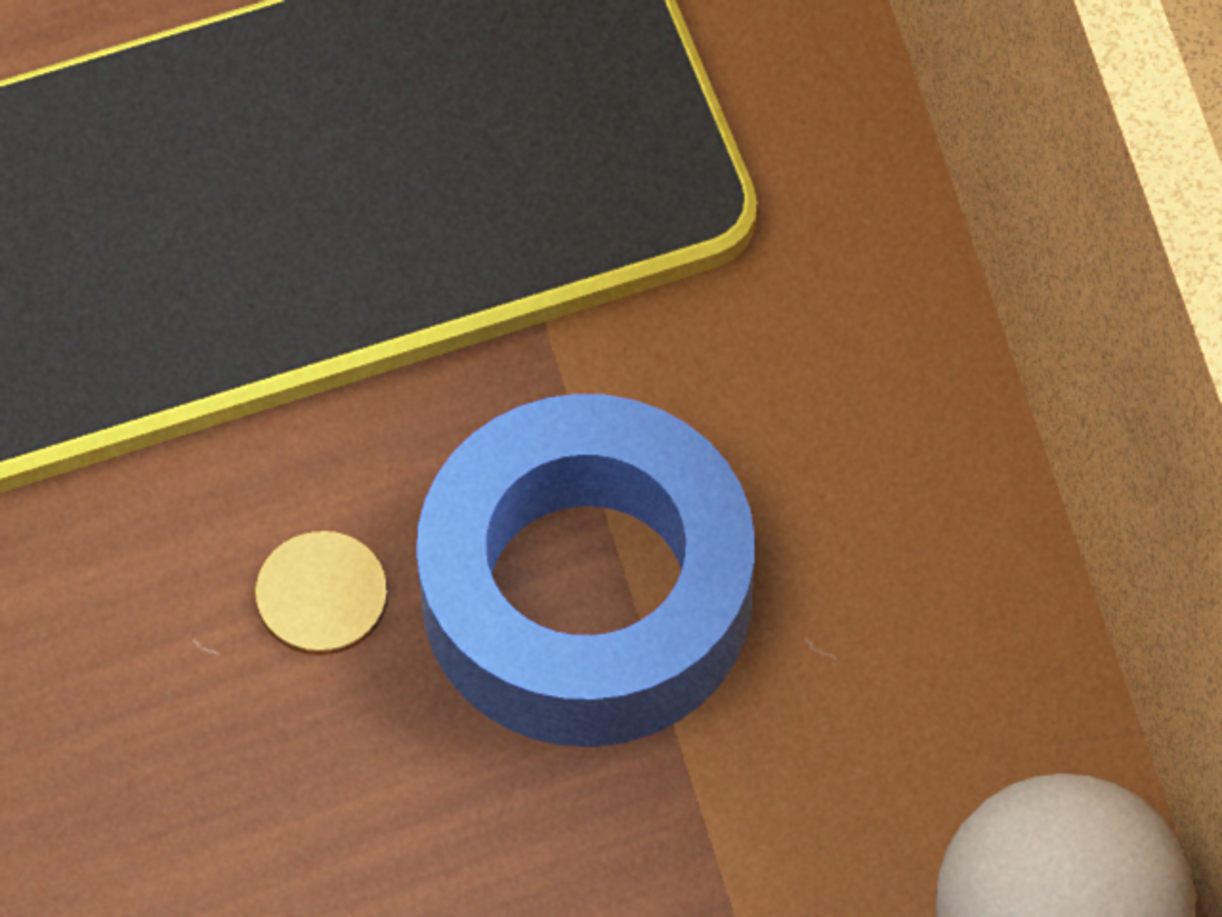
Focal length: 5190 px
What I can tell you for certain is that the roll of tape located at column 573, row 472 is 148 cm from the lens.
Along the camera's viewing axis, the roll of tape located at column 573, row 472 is 148 cm out.
